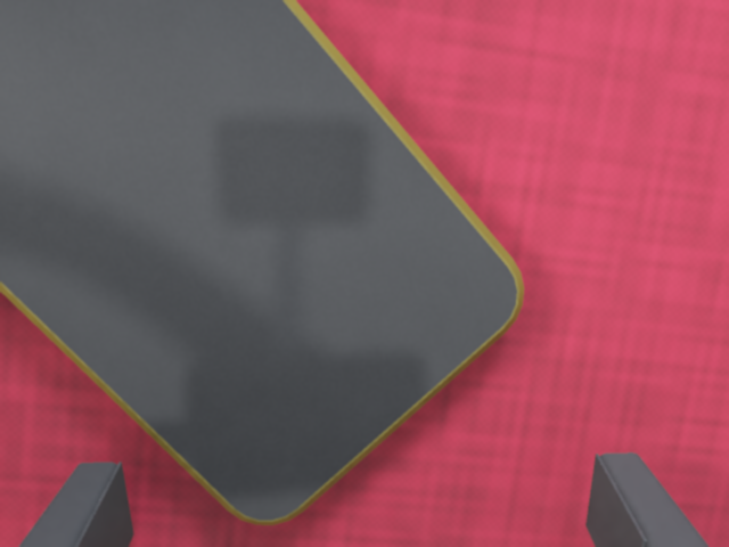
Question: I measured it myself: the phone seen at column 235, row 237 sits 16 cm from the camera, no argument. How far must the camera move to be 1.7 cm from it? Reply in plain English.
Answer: Going by the figure you gave, it's 14.3 cm.

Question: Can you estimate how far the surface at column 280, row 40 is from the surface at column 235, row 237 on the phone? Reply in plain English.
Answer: A string stretched from the surface at column 235, row 237 on the phone to the surface at column 280, row 40 would measure 4.7 cm.

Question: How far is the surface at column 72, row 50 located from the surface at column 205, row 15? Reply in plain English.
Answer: A straight line from the surface at column 72, row 50 to the surface at column 205, row 15 would be 3.1 cm long.

